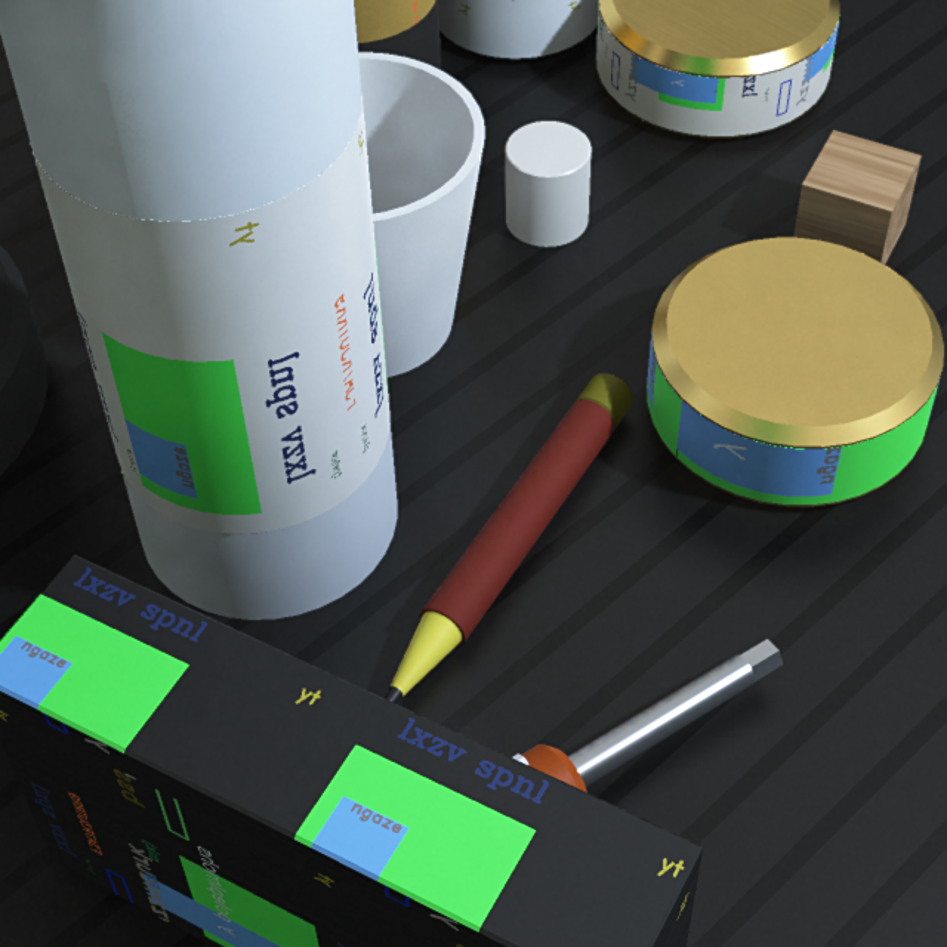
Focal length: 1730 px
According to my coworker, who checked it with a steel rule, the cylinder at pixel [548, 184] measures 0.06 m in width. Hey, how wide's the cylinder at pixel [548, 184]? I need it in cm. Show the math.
Real span ≈ 6.0 cm, as given
So the width is 6.0 cm.
